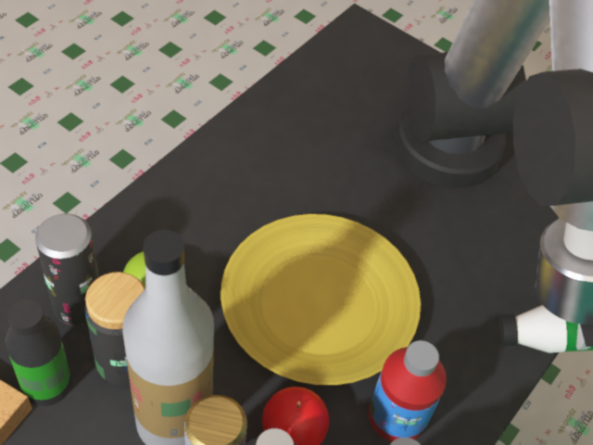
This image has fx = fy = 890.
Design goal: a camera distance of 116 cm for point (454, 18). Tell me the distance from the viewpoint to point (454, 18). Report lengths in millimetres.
around 2562 mm
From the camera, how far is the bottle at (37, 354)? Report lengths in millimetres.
around 817 mm
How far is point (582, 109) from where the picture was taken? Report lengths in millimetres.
around 640 mm
